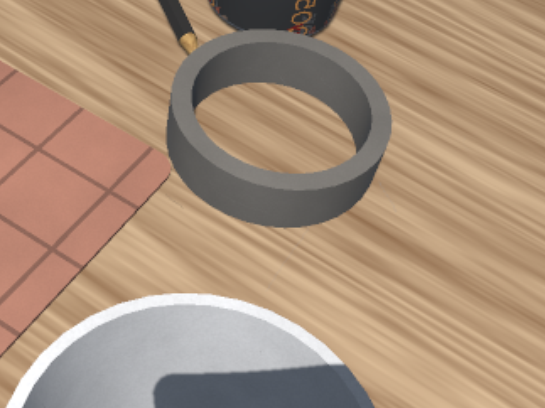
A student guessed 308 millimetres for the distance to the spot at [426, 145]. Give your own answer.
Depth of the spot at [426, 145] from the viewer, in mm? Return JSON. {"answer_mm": 398}
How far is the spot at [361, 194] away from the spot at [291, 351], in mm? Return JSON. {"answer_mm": 177}
